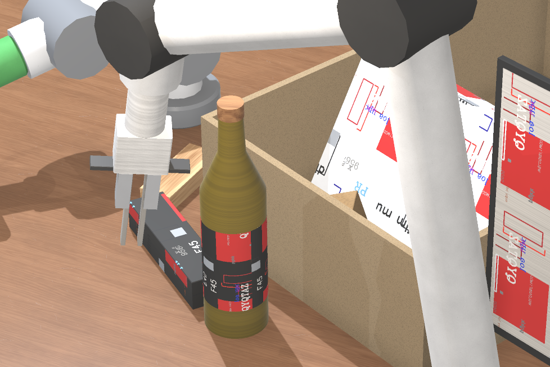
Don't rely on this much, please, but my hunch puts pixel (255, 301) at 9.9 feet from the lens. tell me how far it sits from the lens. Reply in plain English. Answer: Depth: 8.1 feet.
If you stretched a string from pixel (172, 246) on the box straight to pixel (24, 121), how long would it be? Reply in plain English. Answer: Estimated: 1.4 feet.
